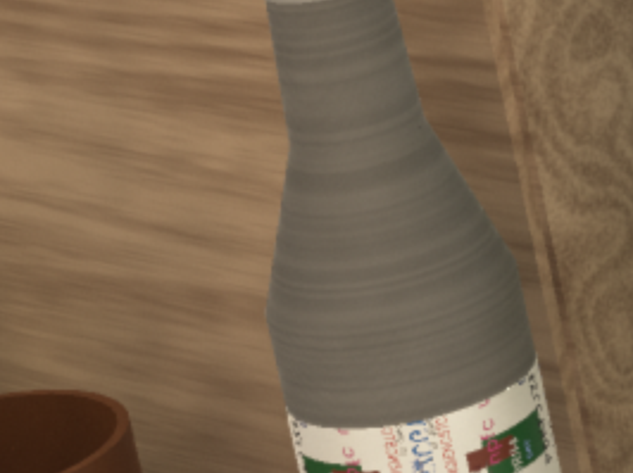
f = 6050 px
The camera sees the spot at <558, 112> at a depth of 1.44 meters.
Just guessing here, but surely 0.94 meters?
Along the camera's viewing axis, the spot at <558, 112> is 1.44 meters out.
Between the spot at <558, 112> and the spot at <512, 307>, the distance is 0.06 meters.
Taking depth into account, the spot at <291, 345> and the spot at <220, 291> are 0.16 meters apart.
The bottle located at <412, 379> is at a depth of 1.39 meters.
